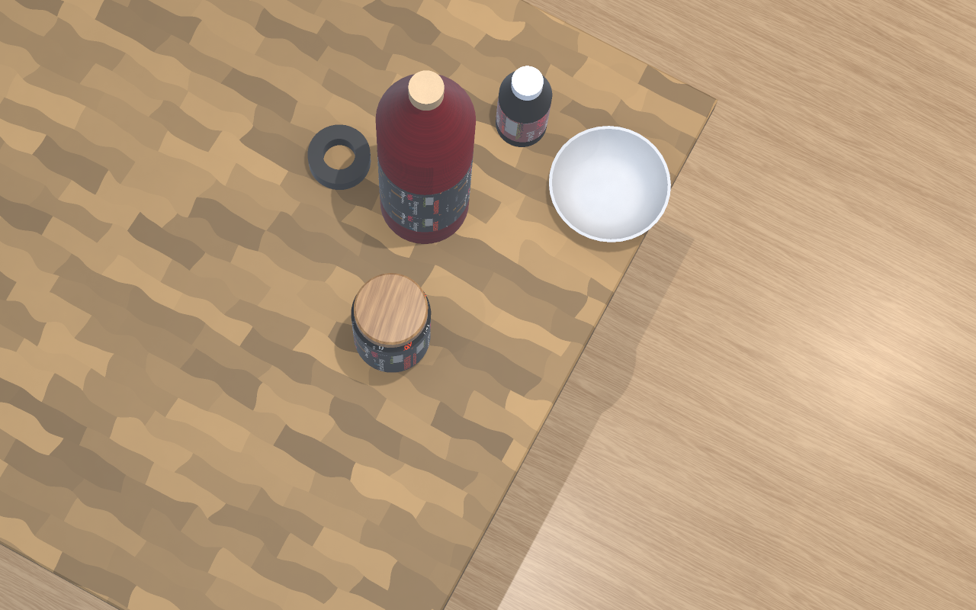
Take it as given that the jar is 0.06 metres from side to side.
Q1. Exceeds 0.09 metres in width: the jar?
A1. No.

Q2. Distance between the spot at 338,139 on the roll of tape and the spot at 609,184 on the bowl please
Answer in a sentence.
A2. As the crow flies, the spot at 338,139 on the roll of tape to the spot at 609,184 on the bowl is 0.23 metres.

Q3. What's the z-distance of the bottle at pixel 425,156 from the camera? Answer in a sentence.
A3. Relative to the camera, the bottle at pixel 425,156 sits at a depth of 1.44 metres.

